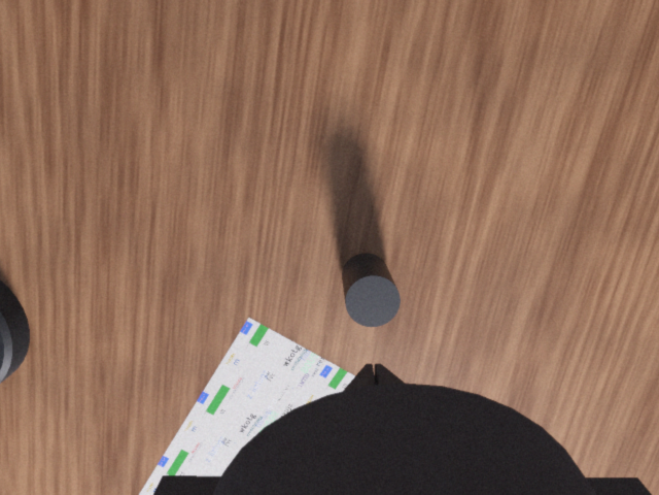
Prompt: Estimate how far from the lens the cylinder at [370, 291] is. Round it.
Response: 0.24 meters.

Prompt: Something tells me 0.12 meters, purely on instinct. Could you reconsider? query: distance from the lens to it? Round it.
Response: 0.24 meters.

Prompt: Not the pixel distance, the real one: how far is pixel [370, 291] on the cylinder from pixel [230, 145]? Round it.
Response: 0.12 meters.

